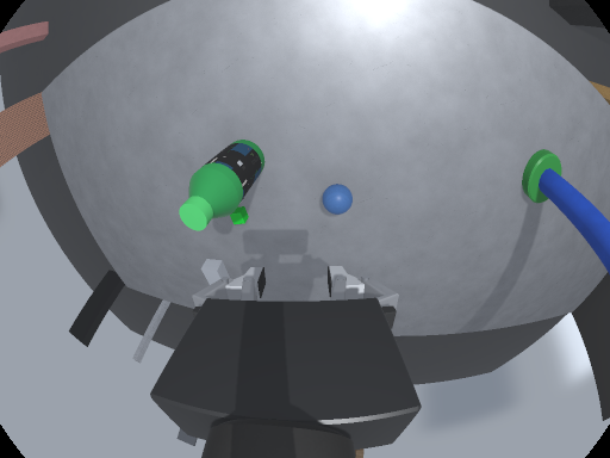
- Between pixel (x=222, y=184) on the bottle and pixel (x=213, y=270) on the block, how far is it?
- 26.4 cm
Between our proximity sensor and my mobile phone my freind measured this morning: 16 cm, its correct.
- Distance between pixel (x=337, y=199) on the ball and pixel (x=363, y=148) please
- 7.3 cm
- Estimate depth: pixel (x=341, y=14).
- 16.2 cm
